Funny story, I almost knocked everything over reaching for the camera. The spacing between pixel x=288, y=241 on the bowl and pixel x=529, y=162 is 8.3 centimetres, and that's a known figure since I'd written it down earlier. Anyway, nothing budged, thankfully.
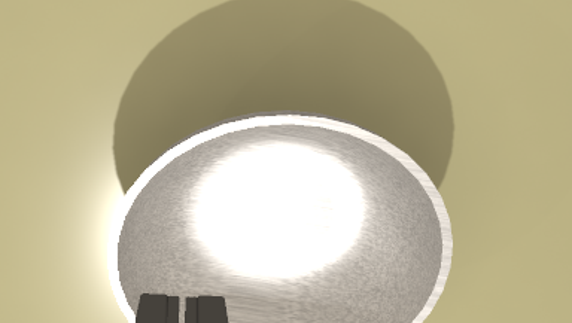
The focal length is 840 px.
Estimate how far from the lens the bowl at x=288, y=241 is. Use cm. 29.4 cm
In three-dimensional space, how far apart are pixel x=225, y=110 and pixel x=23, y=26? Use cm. 6.9 cm
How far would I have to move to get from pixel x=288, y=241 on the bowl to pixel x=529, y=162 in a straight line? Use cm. 8.3 cm
